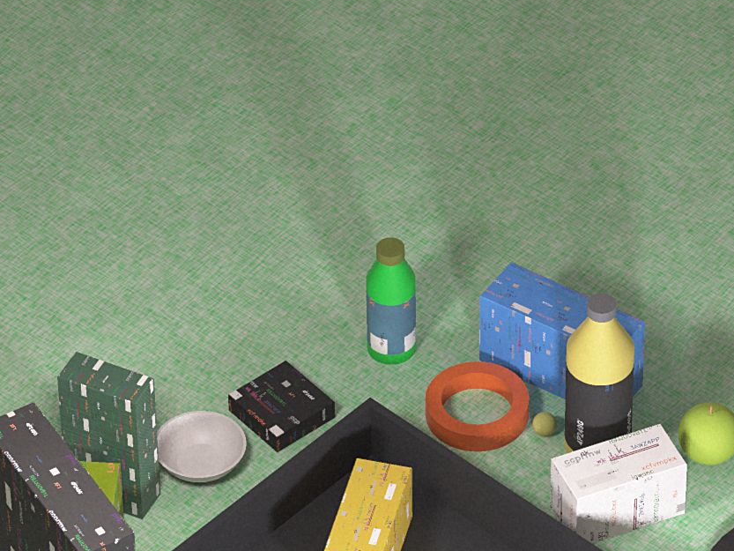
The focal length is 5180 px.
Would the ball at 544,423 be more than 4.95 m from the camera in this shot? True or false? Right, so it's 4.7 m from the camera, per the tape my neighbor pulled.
False
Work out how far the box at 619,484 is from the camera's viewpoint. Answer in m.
4.58
